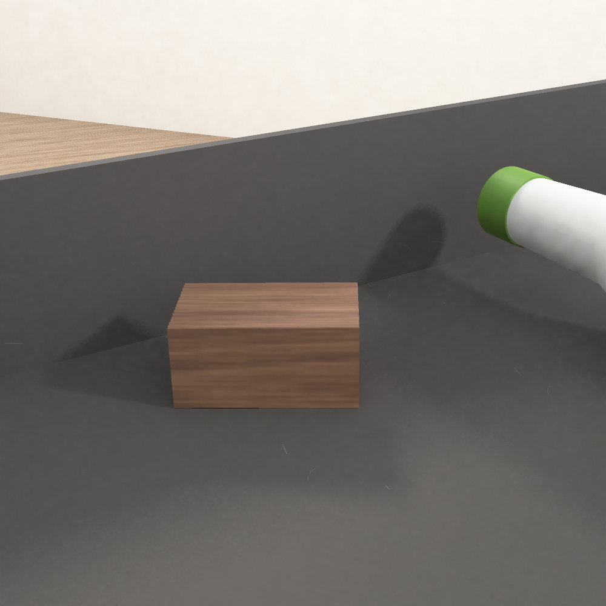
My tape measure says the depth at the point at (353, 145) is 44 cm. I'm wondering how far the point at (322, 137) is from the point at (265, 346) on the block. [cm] Approx. 12.3 cm
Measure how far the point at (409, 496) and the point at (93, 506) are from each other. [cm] Approx. 10.4 cm
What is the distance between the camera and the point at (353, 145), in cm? 44 cm
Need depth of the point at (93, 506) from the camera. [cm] Approx. 30.7 cm
